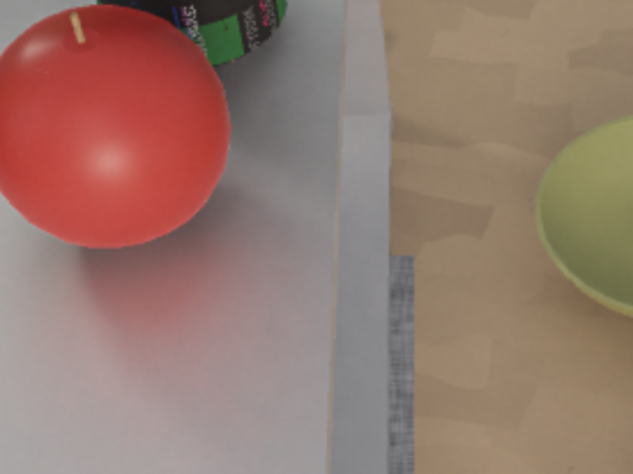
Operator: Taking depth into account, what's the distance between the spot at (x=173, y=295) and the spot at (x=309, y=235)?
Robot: 5 cm
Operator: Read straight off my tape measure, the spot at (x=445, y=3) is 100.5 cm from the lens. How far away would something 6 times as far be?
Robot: 603 cm
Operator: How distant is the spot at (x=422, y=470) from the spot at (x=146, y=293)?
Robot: 25.1 cm
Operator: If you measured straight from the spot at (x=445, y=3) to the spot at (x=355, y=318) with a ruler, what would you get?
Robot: 26.2 cm
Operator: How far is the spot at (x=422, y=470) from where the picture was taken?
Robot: 77.3 cm
